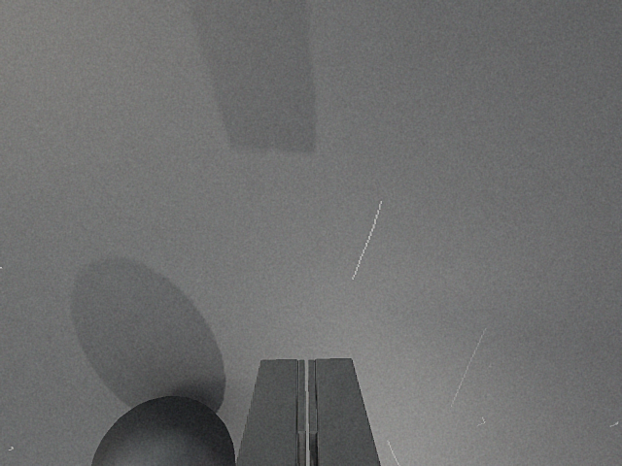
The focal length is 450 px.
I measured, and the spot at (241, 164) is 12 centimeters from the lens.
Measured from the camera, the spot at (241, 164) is 12 centimeters away.
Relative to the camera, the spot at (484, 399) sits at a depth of 15.7 centimeters.
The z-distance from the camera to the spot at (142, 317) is 14.4 centimeters.
